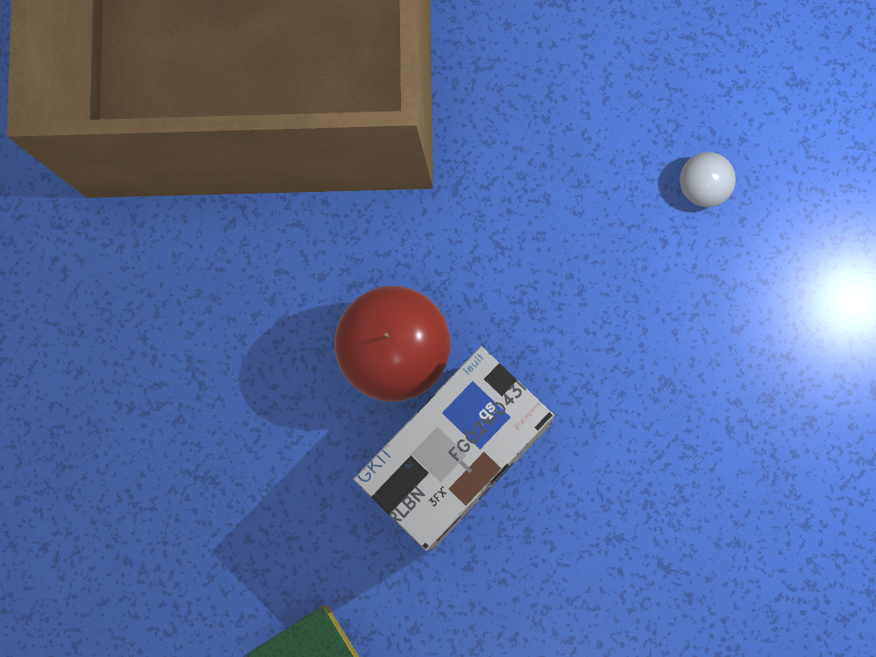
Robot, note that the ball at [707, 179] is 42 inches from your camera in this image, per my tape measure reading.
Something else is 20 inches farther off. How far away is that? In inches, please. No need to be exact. 62
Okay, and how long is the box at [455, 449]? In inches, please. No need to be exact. 5
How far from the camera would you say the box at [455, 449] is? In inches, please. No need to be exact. 39
